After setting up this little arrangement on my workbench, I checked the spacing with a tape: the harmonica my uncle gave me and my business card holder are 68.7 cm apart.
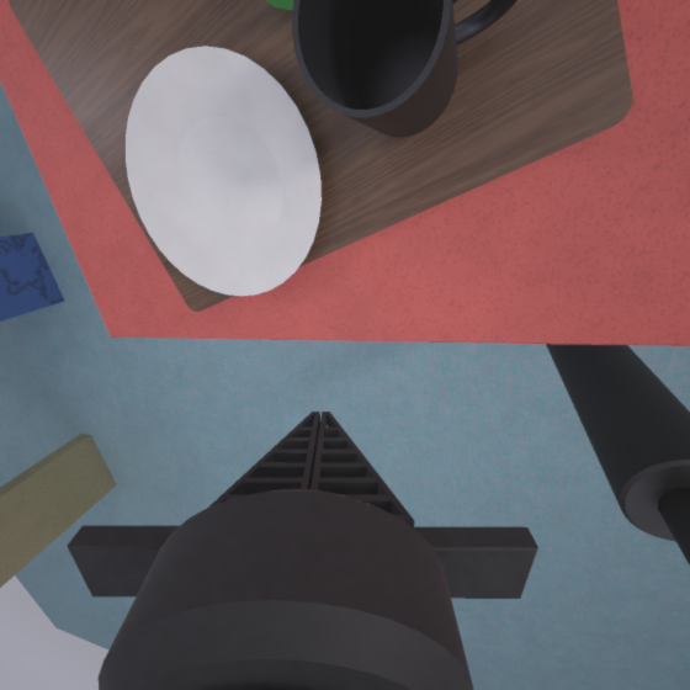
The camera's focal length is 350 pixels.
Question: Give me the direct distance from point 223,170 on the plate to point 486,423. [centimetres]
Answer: 120.4 cm

